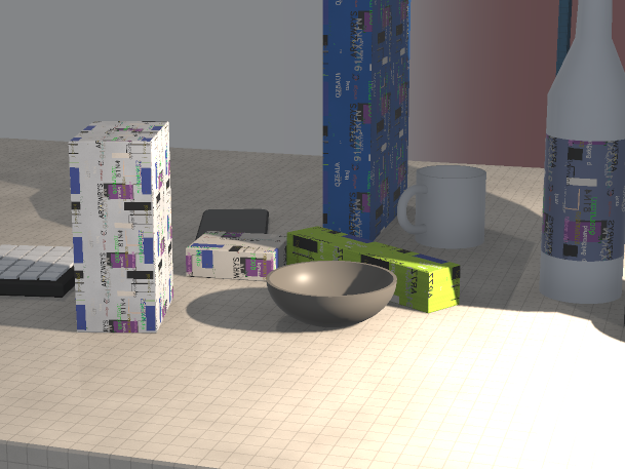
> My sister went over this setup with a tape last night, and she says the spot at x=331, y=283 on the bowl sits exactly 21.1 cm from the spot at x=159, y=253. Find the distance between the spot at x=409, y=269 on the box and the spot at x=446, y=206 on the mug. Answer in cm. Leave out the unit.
27.5
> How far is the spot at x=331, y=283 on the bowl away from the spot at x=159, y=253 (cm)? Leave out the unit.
21.1
